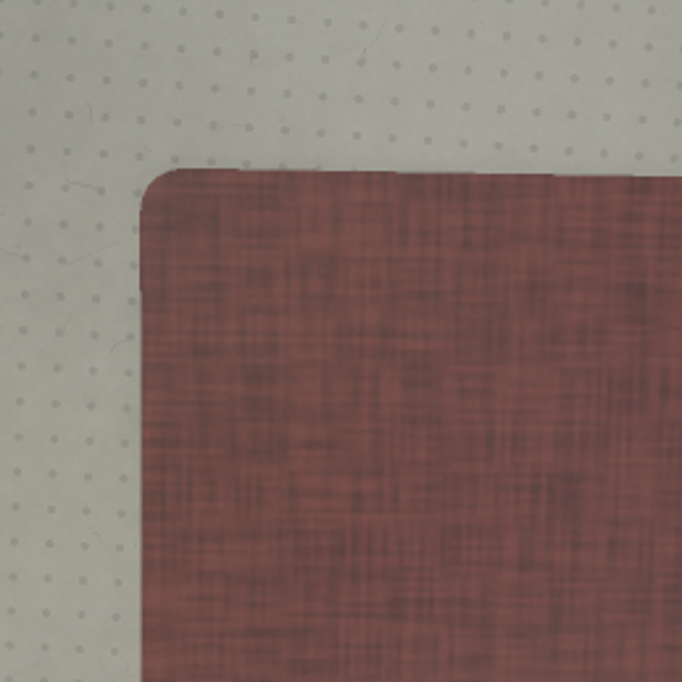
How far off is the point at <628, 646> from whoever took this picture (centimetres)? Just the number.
22.6
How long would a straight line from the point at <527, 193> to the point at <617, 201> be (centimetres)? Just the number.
2.3
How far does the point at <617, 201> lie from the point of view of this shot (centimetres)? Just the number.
23.6
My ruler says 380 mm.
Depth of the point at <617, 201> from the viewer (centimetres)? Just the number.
38
